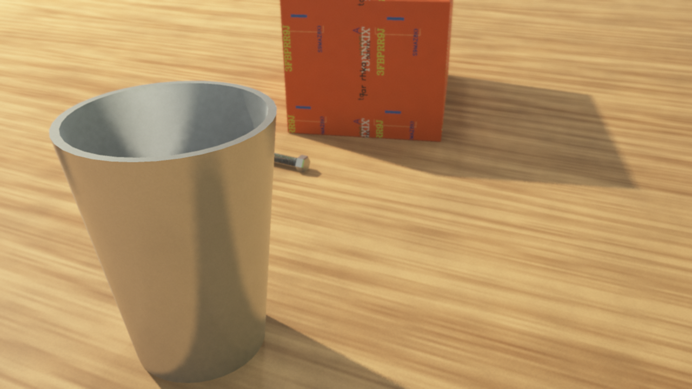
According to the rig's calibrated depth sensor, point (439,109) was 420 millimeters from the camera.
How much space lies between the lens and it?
420 millimeters.
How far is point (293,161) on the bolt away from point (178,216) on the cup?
204 millimeters.
